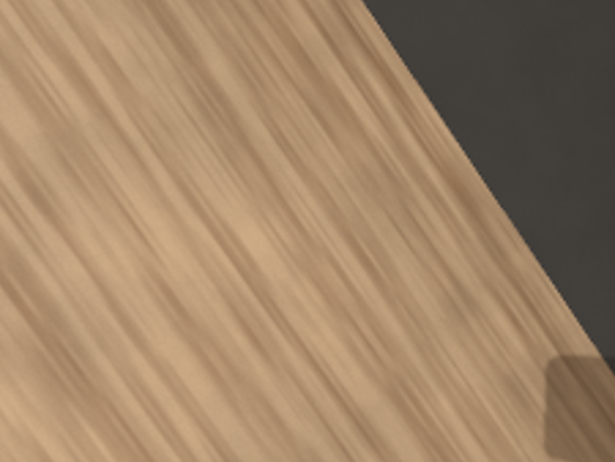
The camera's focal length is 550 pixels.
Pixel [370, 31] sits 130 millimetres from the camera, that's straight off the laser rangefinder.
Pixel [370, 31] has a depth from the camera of 130 millimetres.
